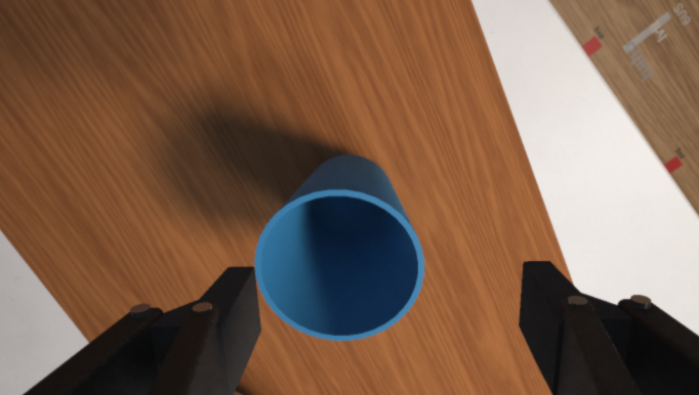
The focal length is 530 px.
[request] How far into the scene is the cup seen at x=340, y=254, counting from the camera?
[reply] About 33.9 cm
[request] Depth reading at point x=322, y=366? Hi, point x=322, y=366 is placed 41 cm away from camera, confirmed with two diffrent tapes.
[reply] 41 cm
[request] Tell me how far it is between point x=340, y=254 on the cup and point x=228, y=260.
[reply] About 9.1 cm
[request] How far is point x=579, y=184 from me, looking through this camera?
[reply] About 35 cm
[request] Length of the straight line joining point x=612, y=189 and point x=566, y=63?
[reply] About 9.4 cm
